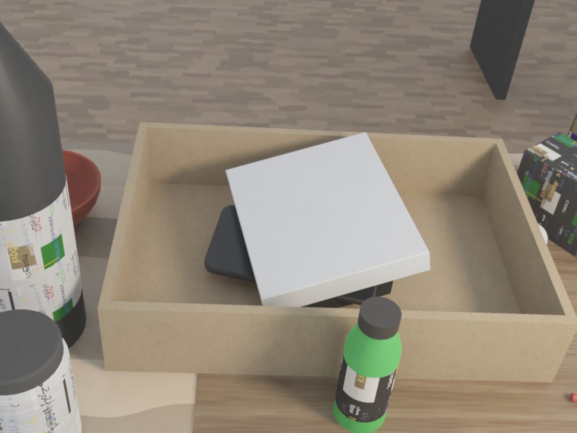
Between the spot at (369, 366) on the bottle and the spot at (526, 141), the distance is 76.8 inches.
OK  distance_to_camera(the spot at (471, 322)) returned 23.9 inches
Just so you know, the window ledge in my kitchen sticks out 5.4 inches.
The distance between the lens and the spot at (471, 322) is 23.9 inches.
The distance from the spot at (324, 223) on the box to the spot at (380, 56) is 83.9 inches.
